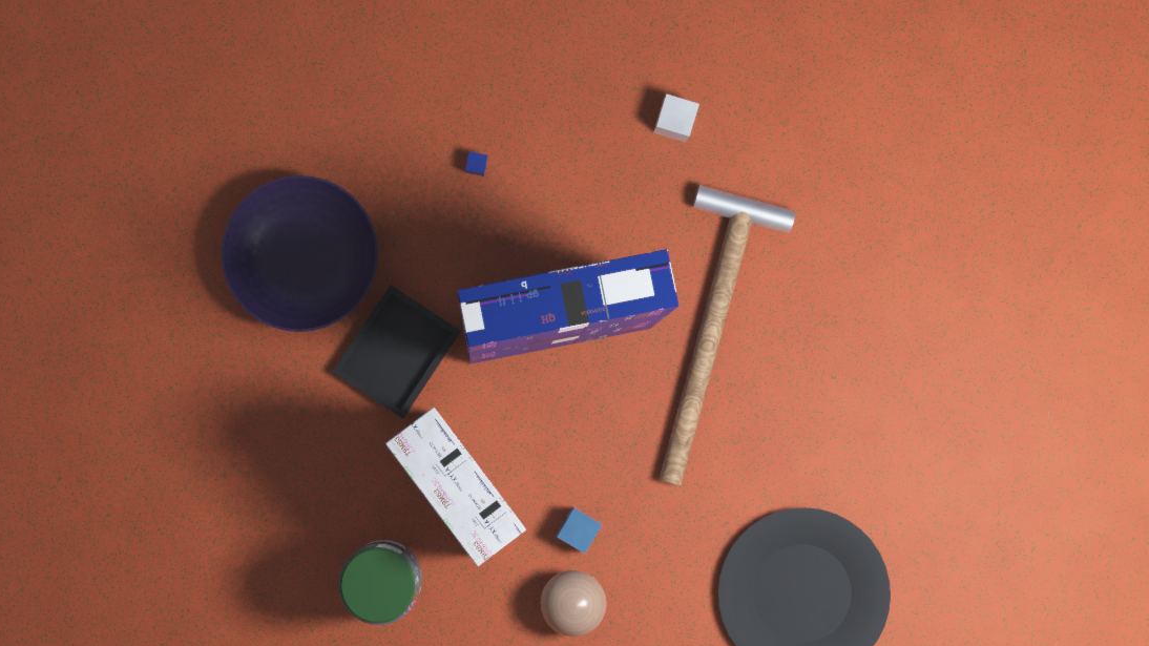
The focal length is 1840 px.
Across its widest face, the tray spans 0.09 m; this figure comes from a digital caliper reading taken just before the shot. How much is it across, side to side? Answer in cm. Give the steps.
Real span ≈ 9.0 cm, as given
So the width is 9.0 cm.
